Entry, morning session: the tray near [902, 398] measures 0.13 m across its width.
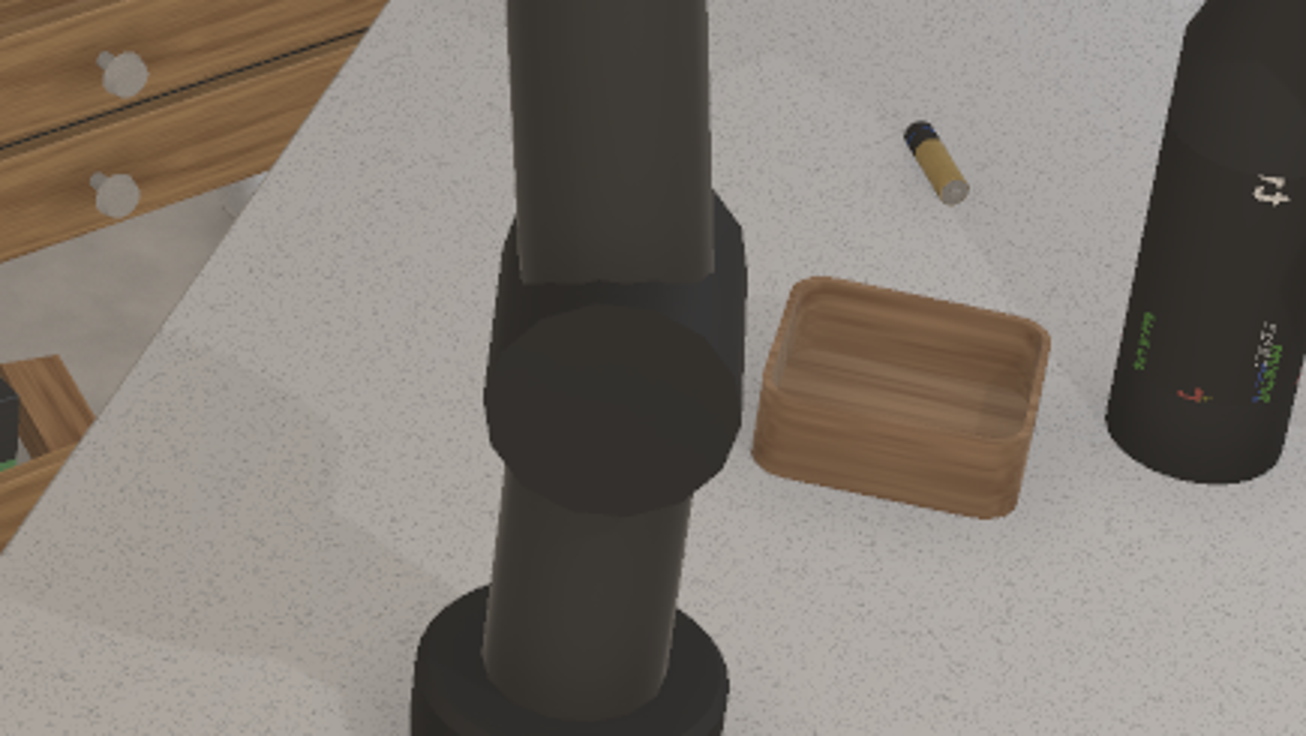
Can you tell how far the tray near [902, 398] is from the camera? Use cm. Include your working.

Real size = 13.0 cm (given)
Endpoints: (767, 369), (1034, 425)
Size in the image = √((1034 − 767)² + (425 − 369)²) = 273 px
Focal length ≈ 4280 px
Depth = focal length × real size / size in the image = 4280 × 13.0 / 273 = 203.8 cm
